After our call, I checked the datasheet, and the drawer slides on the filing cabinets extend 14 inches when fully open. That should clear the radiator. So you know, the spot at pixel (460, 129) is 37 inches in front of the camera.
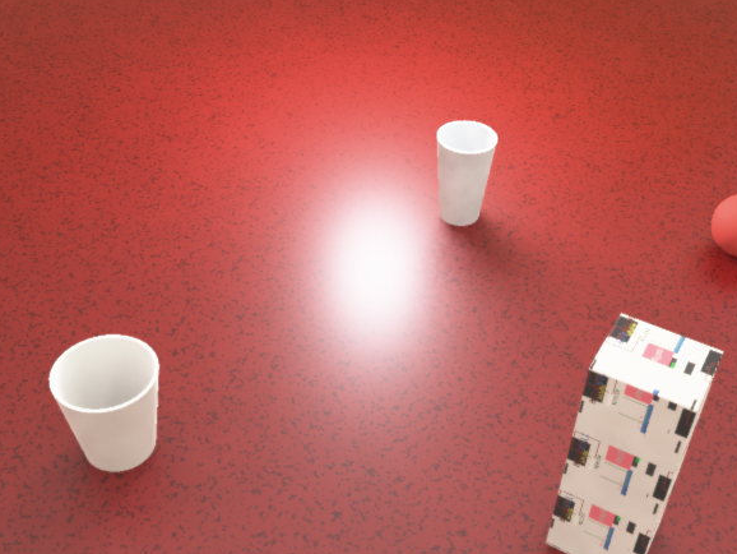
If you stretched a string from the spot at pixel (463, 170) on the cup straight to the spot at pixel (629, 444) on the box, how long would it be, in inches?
15.4 inches.
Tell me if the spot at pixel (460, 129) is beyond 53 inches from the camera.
No.
